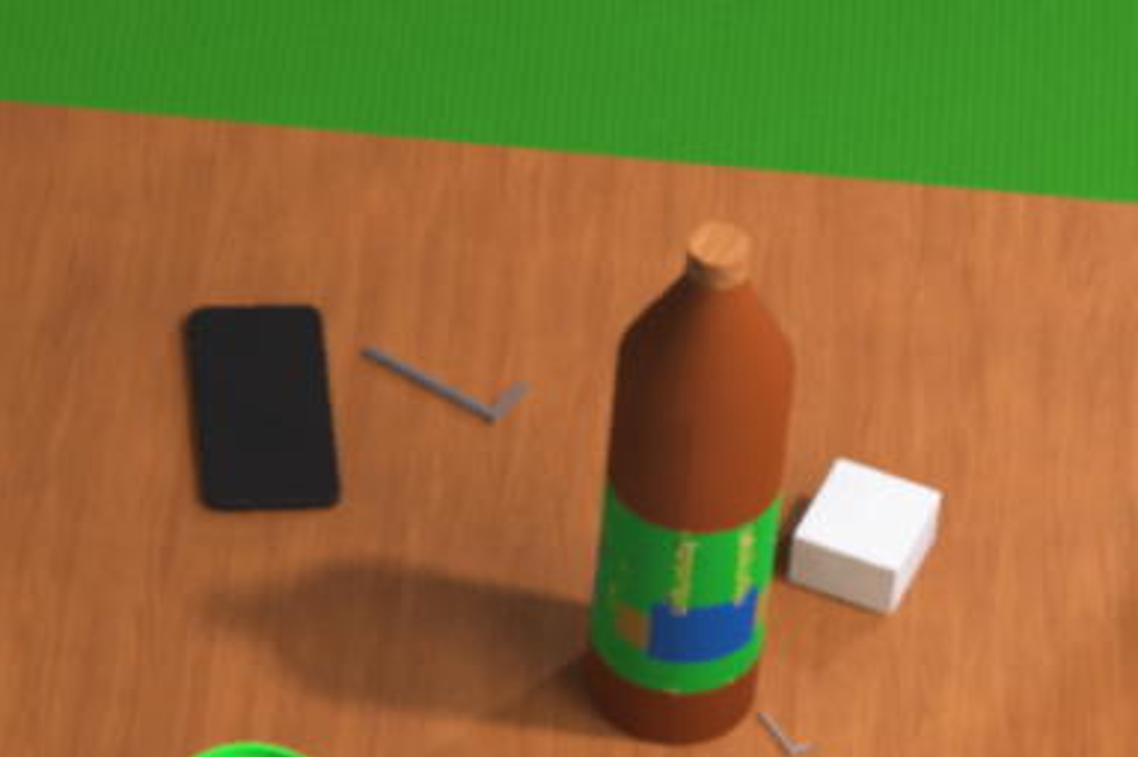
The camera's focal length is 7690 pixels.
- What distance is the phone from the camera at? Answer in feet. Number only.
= 13.3
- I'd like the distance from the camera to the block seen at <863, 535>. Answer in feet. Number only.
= 13
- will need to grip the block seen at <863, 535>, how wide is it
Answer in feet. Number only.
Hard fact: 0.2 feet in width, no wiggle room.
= 0.2
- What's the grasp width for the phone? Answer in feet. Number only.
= 0.2
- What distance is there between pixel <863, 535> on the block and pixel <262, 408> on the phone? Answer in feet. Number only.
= 1
